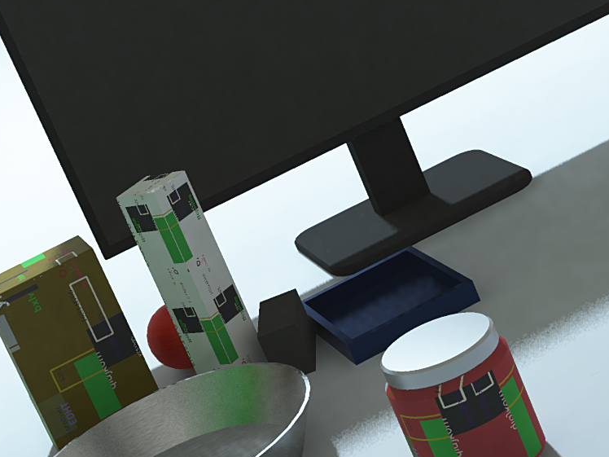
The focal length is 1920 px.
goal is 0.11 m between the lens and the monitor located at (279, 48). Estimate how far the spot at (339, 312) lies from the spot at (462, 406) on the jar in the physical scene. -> Close to 0.46 m.
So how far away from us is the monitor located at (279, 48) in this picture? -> The camera is 1.83 m from the monitor located at (279, 48).
